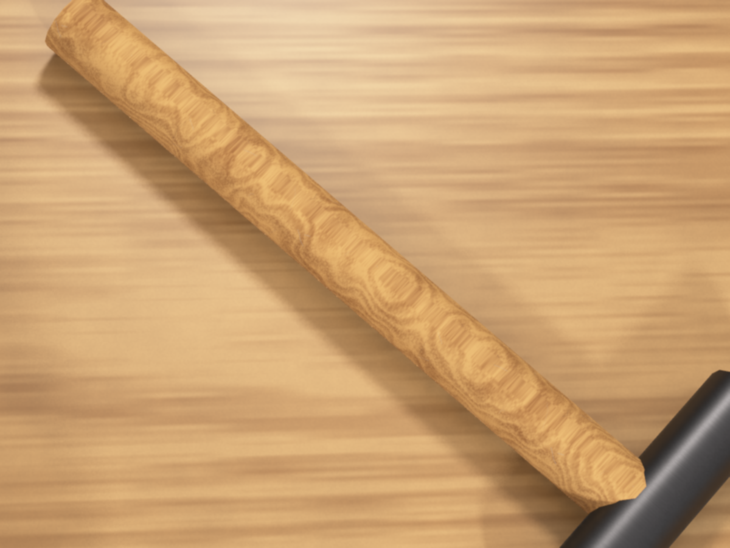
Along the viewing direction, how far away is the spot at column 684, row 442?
I'd estimate 32 inches.
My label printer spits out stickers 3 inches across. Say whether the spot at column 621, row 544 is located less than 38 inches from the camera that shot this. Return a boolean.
true
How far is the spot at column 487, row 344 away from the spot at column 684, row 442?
I'd say 3 inches.
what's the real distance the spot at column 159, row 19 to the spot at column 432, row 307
6 inches or so.
